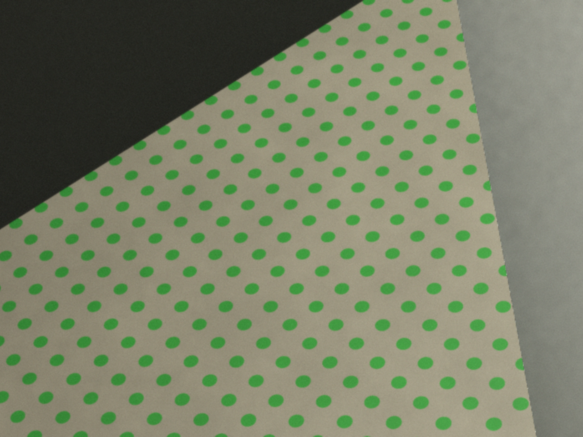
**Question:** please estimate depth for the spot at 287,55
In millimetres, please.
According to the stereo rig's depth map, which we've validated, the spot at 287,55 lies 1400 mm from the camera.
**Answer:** 1400 mm.

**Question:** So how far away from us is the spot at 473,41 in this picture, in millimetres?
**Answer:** 356 mm.

